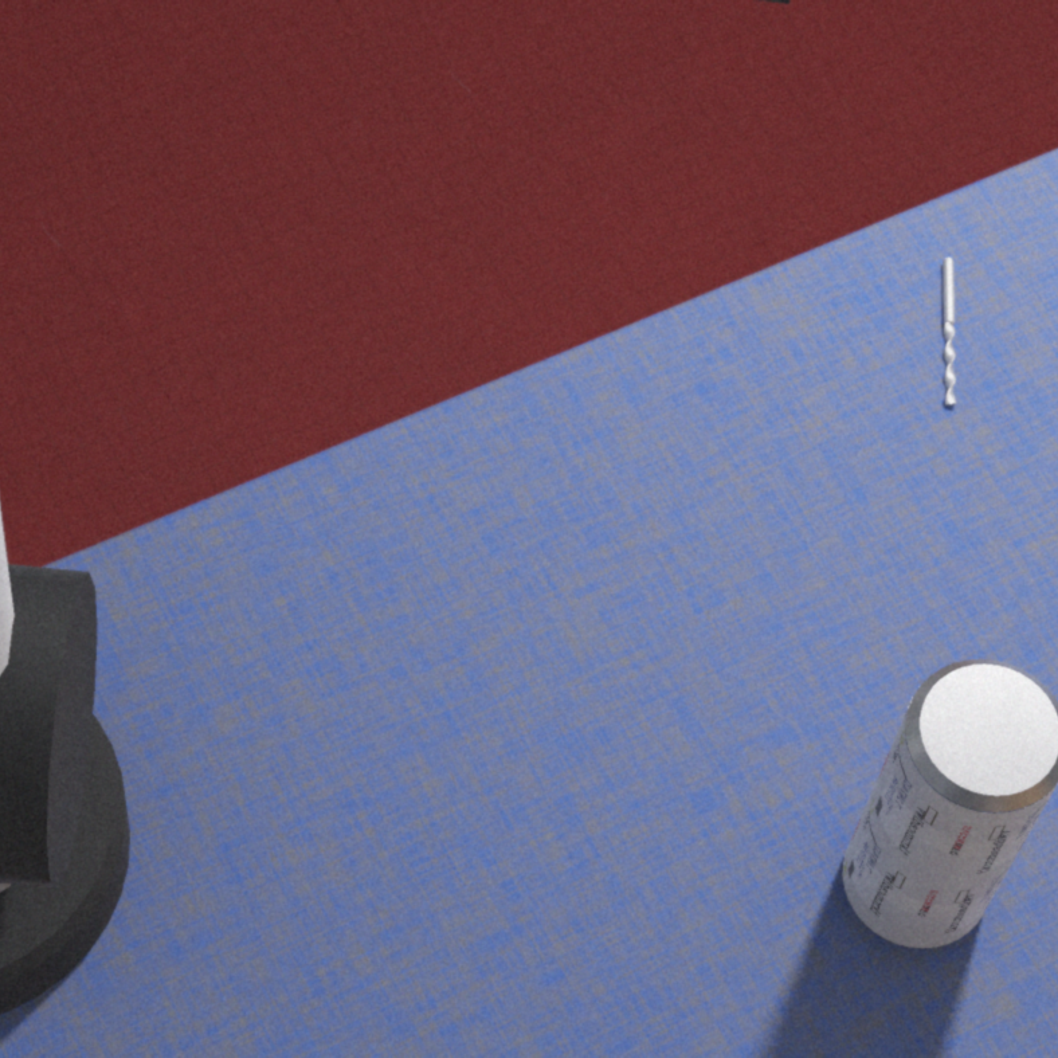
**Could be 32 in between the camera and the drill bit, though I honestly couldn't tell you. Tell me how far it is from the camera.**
The distance between the lens and the drill bit is 45.8 in.

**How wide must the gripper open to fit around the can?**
The span of the can from edge to edge is 2 in.

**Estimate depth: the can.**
The depth of the can is 36.7 in.

